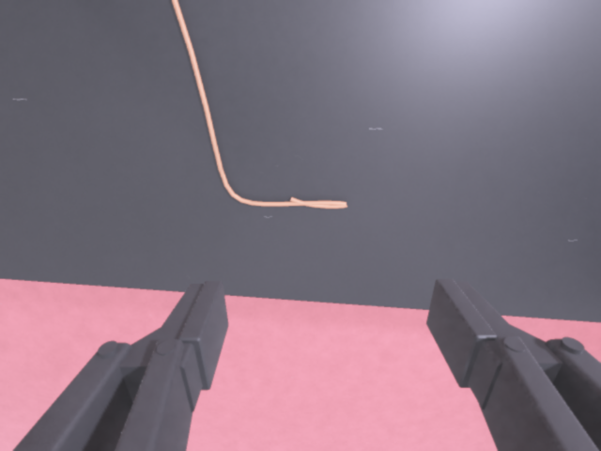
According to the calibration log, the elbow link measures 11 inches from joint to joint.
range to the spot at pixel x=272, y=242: 16 inches
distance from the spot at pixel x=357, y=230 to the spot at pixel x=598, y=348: 61 inches
